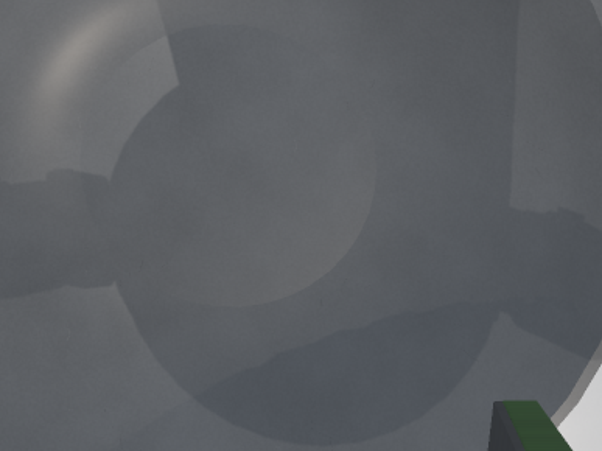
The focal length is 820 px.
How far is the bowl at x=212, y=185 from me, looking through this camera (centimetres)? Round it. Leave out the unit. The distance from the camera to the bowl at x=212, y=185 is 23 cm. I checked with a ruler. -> 23
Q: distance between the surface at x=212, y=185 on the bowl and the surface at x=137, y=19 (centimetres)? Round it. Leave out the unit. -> 5
